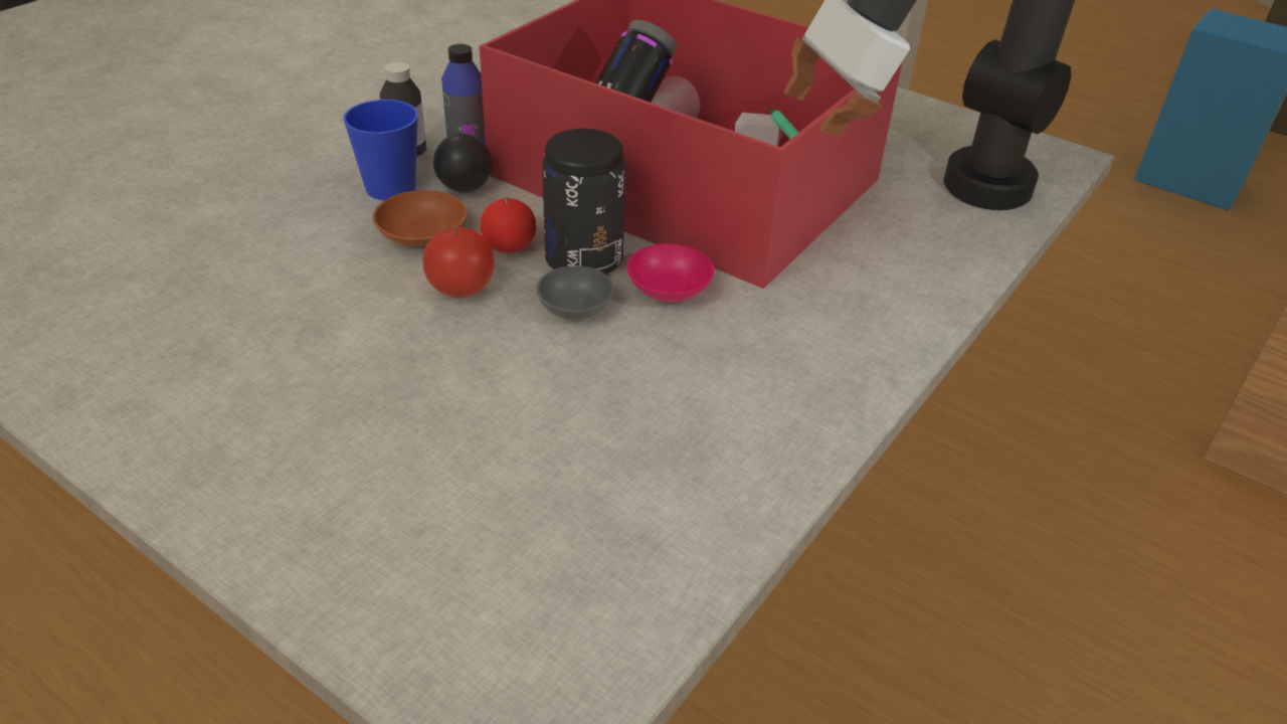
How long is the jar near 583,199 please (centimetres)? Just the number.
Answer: 14.4
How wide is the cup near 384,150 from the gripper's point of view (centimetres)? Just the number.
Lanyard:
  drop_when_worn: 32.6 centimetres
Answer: 7.5
